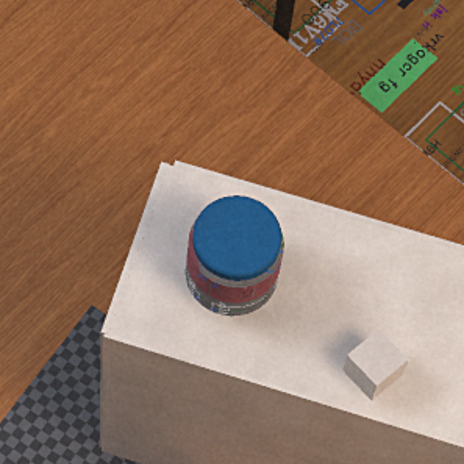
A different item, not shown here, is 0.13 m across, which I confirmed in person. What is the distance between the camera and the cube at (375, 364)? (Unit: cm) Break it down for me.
True size ≈ 5.1 cm
Opposite edges: (355, 383), (394, 345)
Size in pixels = √((394 - 355)² + (383 - 345)²) = 54 px
Focal length ≈ 2110 px
Depth = focal length · true size / size in pixels = 2110 · 5.1 / 54 = 199.3 cm
